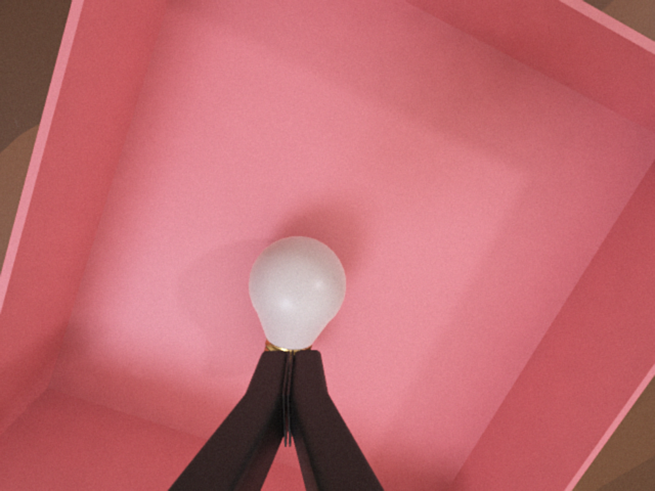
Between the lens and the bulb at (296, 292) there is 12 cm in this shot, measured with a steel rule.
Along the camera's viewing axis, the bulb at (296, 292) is 12 cm out.
